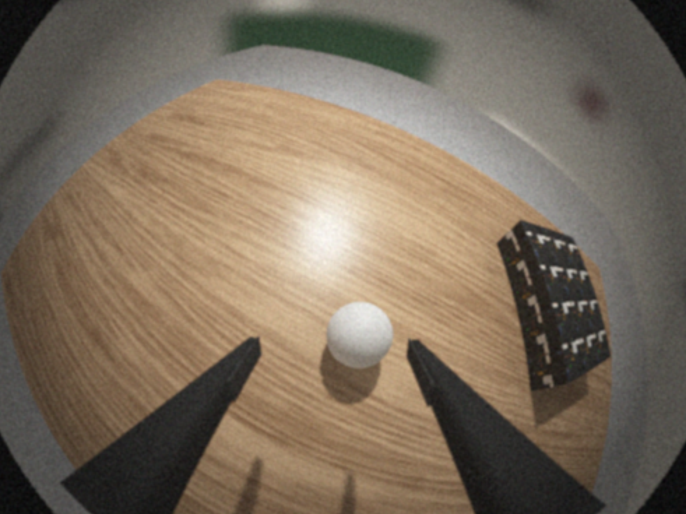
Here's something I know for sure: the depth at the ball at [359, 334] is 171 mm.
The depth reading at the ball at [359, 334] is 171 mm.
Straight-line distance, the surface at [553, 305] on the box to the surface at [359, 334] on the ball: 250 mm.
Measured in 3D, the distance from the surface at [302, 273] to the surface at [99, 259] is 288 mm.
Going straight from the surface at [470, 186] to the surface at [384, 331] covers 361 mm.
